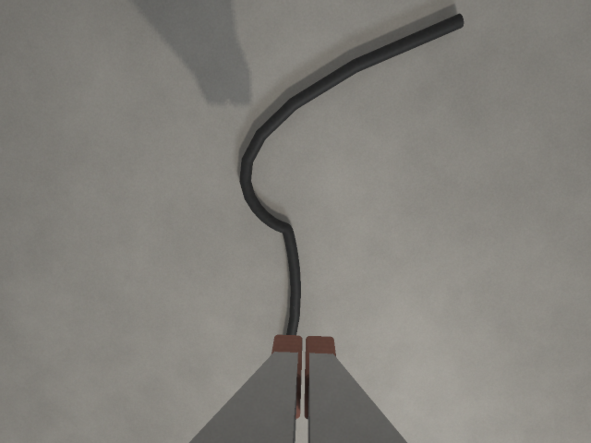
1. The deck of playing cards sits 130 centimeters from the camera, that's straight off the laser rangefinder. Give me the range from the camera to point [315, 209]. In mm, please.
Looks like 188 millimeters.
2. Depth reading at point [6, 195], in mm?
It's roughly 195 millimeters from the lens.
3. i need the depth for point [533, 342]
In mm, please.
The depth is 202 millimeters.
